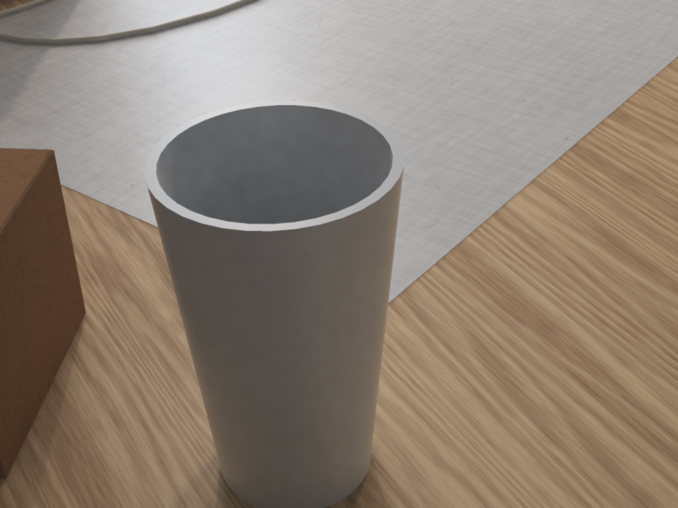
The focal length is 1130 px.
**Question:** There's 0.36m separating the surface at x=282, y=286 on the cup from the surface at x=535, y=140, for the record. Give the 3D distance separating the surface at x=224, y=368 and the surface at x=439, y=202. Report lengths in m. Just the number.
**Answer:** 0.26

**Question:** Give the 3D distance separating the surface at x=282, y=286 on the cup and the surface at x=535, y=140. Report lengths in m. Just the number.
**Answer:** 0.36

